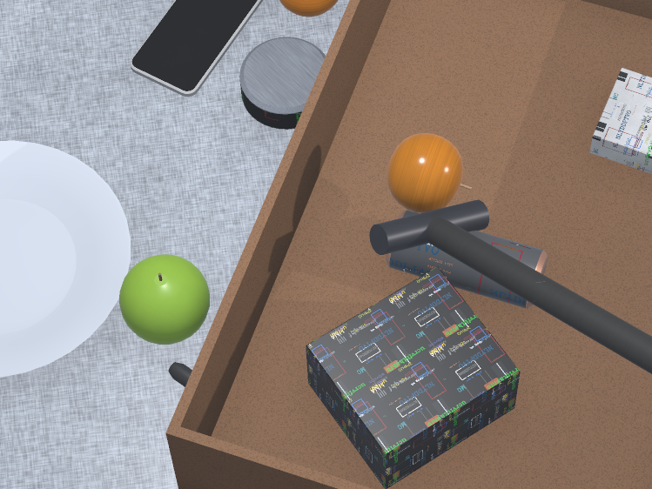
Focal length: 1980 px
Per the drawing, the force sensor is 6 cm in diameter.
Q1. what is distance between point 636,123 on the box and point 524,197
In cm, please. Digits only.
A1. 12

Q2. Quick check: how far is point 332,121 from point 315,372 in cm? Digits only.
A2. 26

